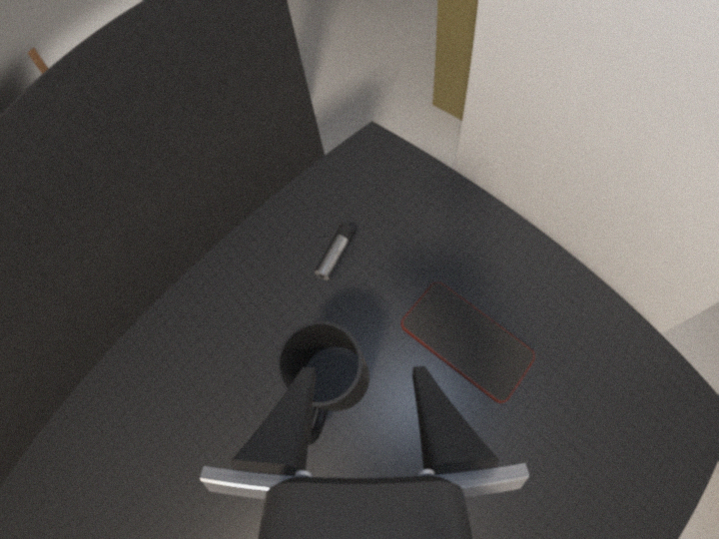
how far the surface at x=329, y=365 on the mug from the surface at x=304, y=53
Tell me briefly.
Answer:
223.5 centimetres or so.
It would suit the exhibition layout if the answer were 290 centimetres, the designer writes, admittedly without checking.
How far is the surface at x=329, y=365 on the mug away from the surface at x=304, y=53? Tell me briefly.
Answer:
It comes to 223.5 centimetres.
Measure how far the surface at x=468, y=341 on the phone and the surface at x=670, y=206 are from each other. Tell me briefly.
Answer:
Looks like 54.7 centimetres.
